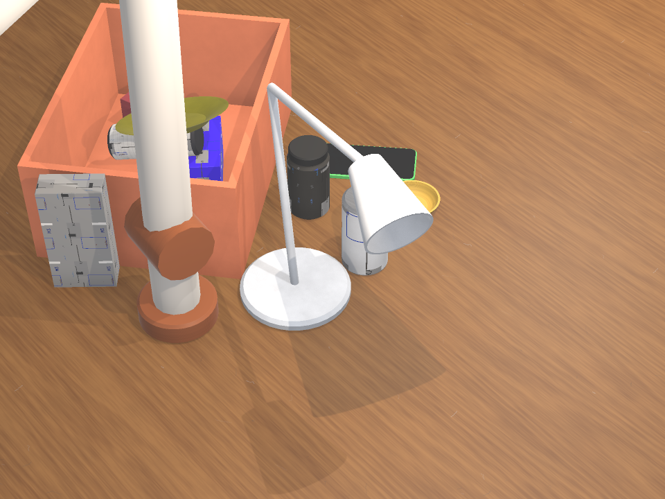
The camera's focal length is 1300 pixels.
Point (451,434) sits 164 centimeters from the camera.
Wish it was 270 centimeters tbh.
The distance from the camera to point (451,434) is 164 centimeters.
